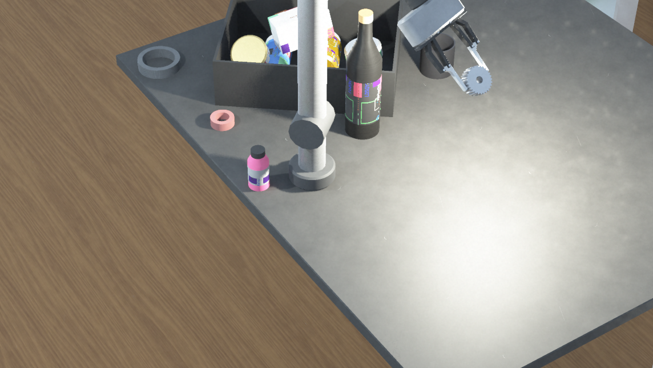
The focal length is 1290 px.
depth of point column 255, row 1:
3.06 metres
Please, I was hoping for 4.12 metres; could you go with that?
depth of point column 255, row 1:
3.06 metres
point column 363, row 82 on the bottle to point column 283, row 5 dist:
0.44 metres
